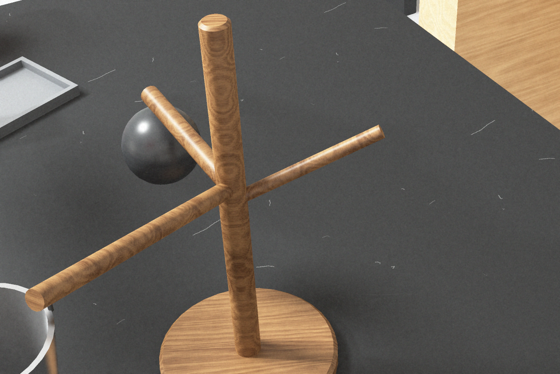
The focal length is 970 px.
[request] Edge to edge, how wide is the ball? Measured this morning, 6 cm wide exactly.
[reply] 6 cm wide.
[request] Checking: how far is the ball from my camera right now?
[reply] It's 75 cm away.
